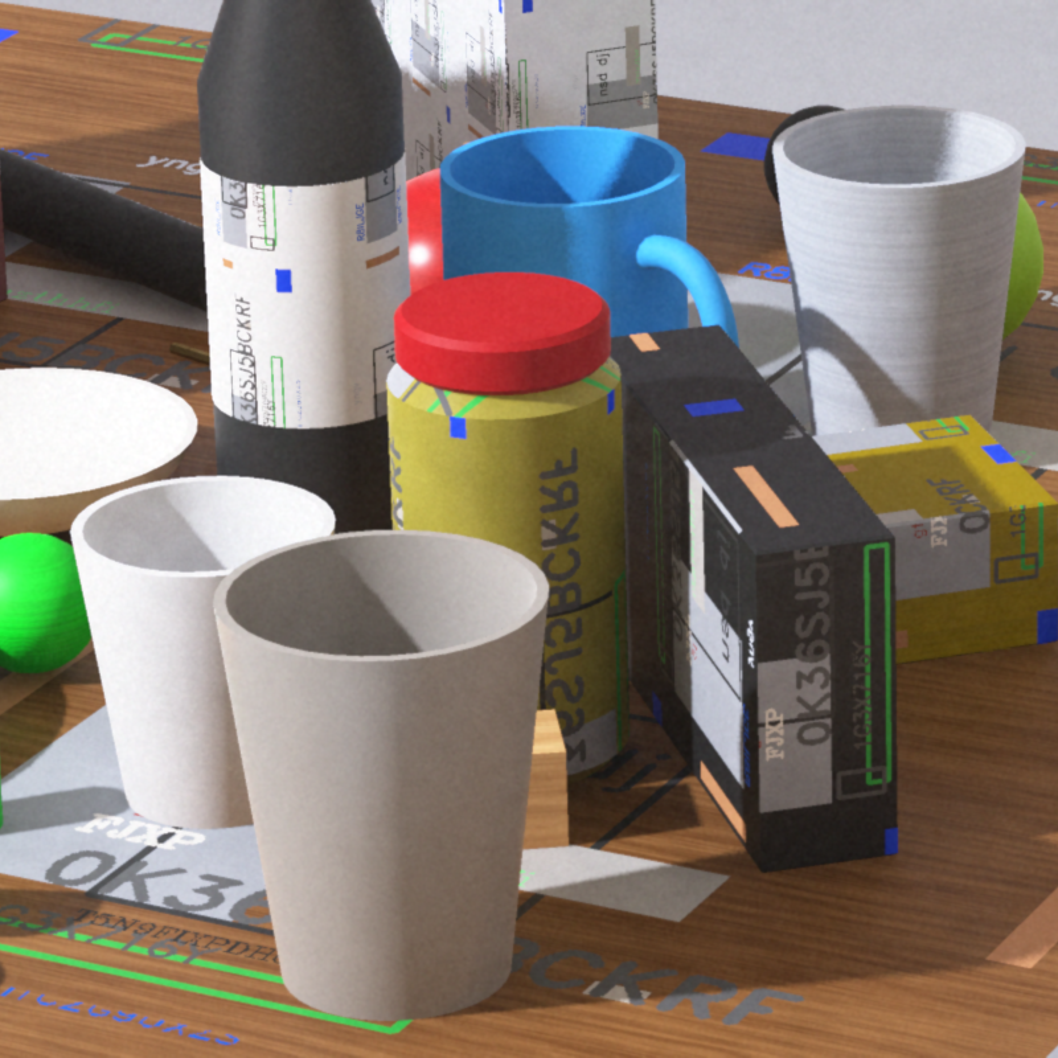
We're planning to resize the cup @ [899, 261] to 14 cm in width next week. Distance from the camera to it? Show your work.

Real span ≈ 6.6 cm
Opposite edges: (790, 271), (1010, 268)
Apparent span = √((1010 − 790)² + (271 − 268)²) = 220 px
Focal length ≈ 6460 px
Distance = focal length × real span ÷ apparent span = 6460 × 6.6 ÷ 220 = 193.8 cm
